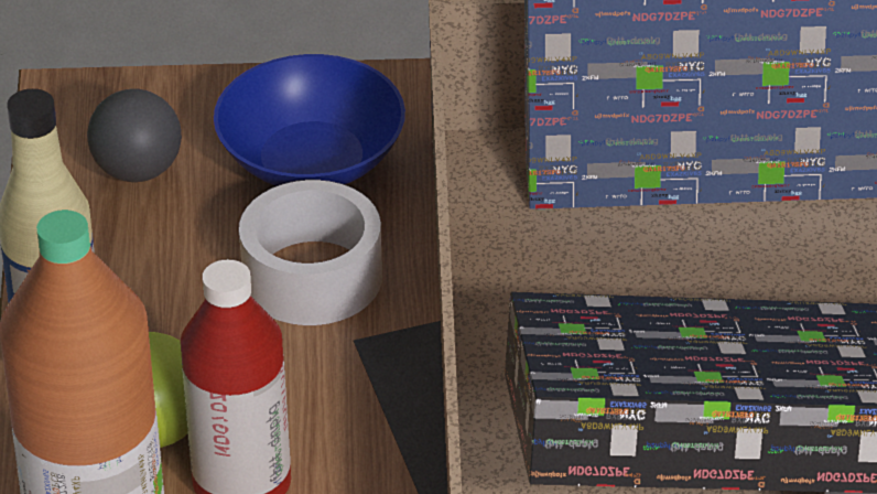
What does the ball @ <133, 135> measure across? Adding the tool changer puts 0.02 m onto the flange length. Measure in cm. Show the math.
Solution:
Depth ~ 273.9 cm
Edge pixels: (101, 168), (167, 102)
Span in the image = sqrt((167 - 101)**2 + (168 - 102)**2) = 93 px
Focal length ~ 3860 px
True span = depth * span in the image / focal length = 273.9 * 93 / 3860 = 6.6 cm
